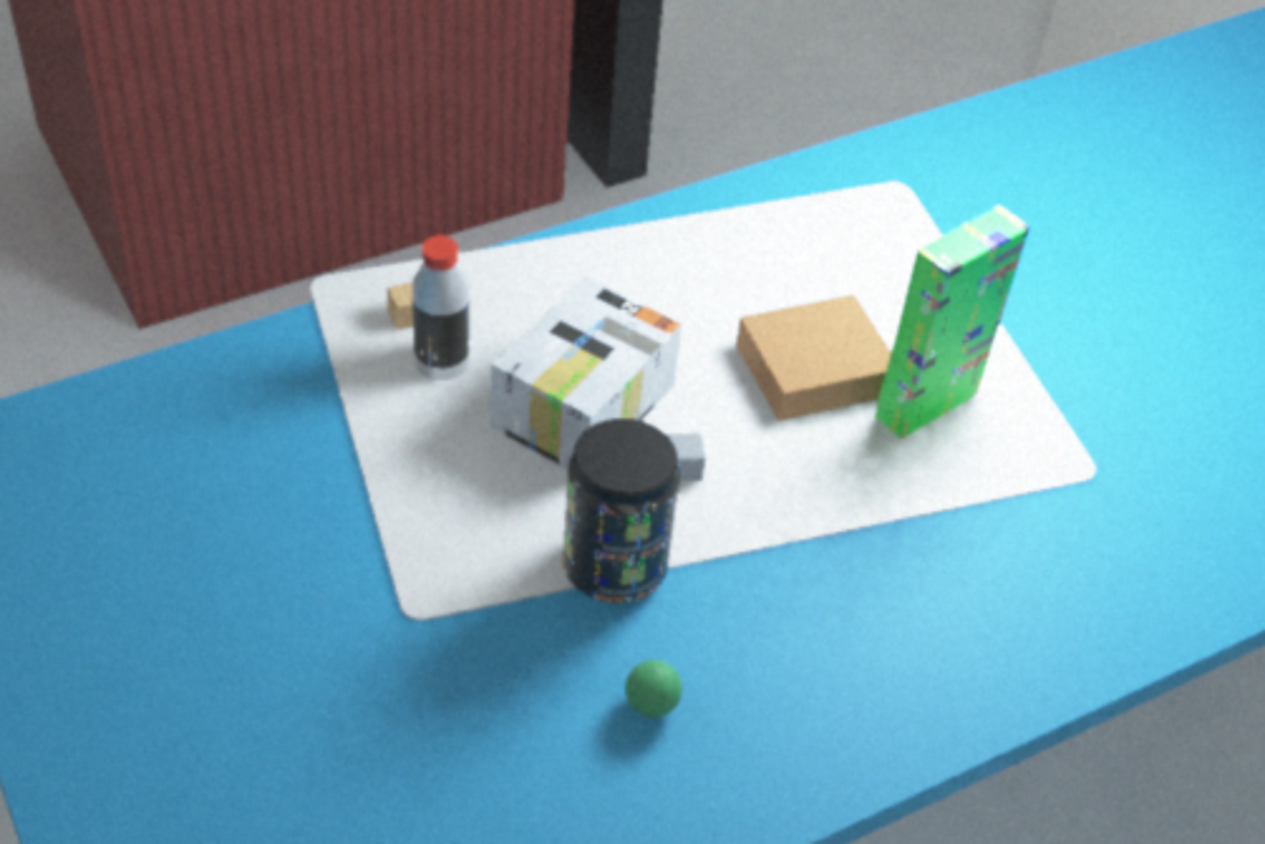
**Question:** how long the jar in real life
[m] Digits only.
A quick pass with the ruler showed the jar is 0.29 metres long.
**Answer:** 0.29

